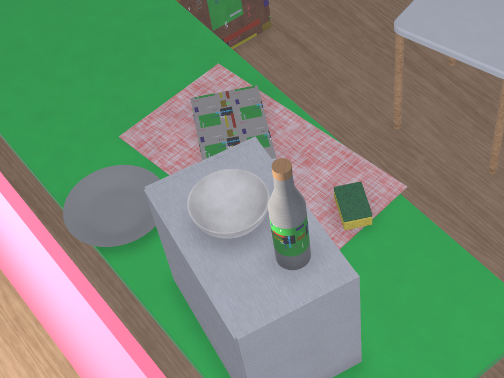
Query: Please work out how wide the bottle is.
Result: About 0.06 m.
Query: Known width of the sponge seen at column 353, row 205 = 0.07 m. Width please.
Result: 0.07 m.
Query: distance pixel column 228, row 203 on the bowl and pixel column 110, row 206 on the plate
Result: About 0.52 m.
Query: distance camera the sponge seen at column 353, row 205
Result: About 1.96 m.
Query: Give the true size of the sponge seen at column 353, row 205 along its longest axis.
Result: About 0.1 m.
